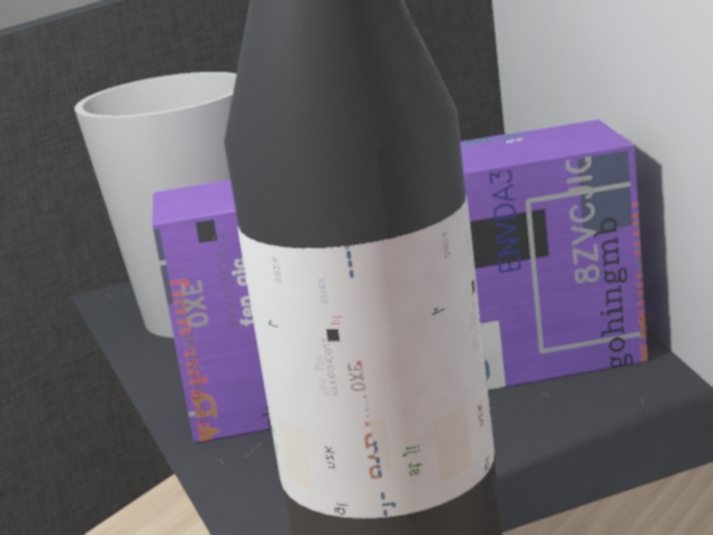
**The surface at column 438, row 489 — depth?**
Approximately 35.3 cm

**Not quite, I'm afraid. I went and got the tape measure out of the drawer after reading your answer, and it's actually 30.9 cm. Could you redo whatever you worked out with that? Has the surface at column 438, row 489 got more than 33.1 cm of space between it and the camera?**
No

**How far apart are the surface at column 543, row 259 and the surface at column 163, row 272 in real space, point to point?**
Approximately 11.9 cm

